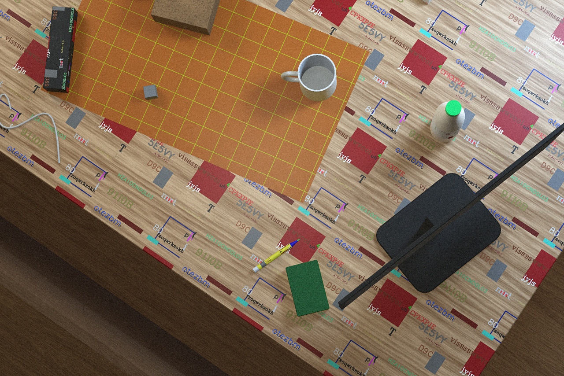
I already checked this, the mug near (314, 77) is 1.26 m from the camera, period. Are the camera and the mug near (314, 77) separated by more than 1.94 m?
No
